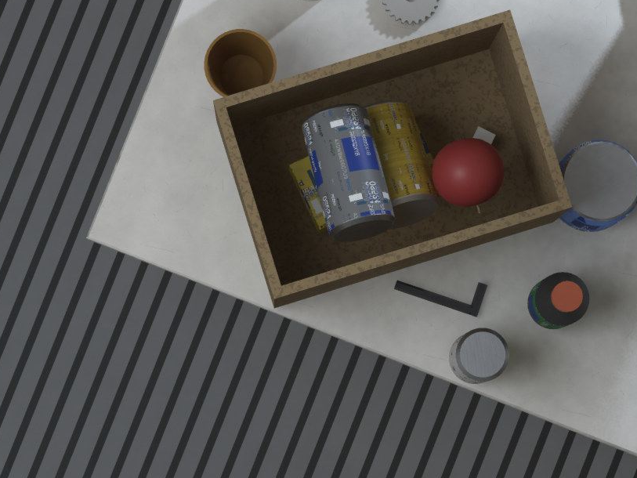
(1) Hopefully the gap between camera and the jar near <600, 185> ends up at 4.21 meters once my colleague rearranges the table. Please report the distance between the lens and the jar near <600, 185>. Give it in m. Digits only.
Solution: 3.33
